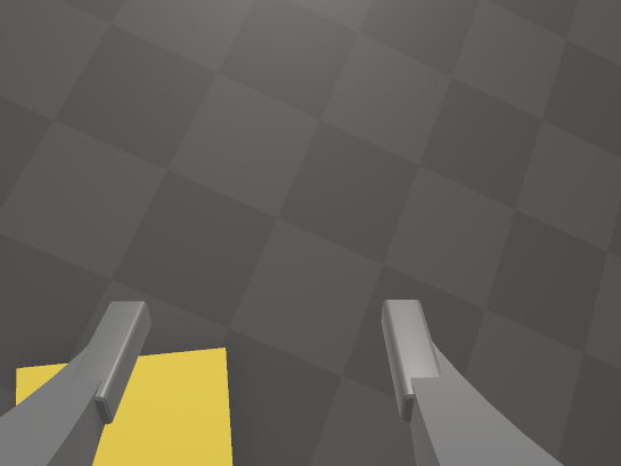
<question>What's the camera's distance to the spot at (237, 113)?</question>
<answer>Roughly 25 cm</answer>
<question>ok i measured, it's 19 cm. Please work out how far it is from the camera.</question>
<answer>19 cm</answer>
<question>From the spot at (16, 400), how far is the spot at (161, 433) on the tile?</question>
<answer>Roughly 4 cm</answer>
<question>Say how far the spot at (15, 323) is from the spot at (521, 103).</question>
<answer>Roughly 21 cm</answer>
